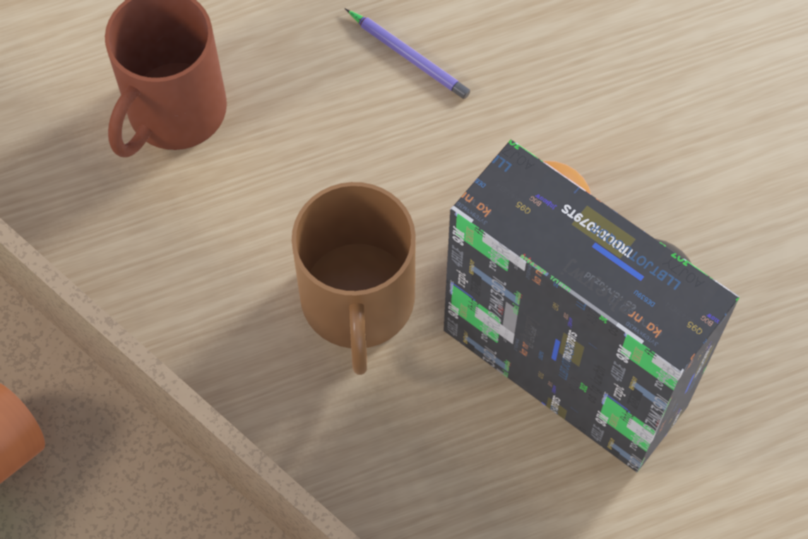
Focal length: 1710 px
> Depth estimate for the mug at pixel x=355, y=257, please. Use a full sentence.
The camera is separated from the mug at pixel x=355, y=257 by 125 centimeters.
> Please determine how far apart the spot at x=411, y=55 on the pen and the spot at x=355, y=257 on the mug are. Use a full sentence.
Going straight from the spot at x=411, y=55 on the pen to the spot at x=355, y=257 on the mug covers 17.2 centimeters.
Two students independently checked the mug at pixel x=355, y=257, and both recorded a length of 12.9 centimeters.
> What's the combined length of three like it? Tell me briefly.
It works out to 38.7 centimeters.
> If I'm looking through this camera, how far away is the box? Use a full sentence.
The z-distance from the camera to the box is 102.4 centimeters.
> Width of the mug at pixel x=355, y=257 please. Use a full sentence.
The width across the mug at pixel x=355, y=257 works out to 8.1 centimeters.
